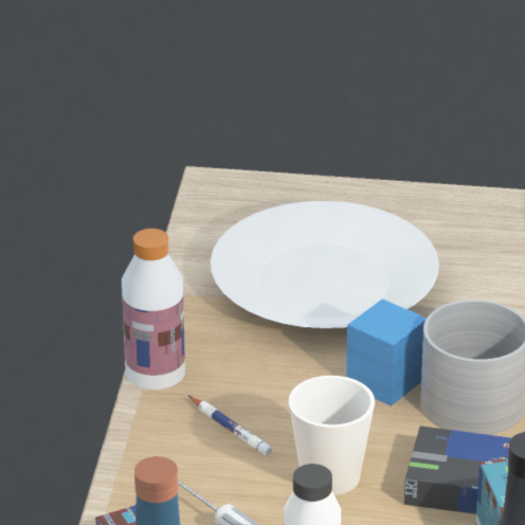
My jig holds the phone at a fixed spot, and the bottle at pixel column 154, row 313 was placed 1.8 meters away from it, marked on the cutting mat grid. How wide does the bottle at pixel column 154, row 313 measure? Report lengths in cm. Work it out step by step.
Distance = 180.0 cm (your figure)
Opposite edges: (122, 310), (184, 307)
Size in the image = sqrt((184 - 122)^2 + (310 - 307)^2) = 62 px
Focal length ≈ 2530 px
True size = distance * size in the image / focal length = 180.0 * 62 / 2530 = 4.4 cm
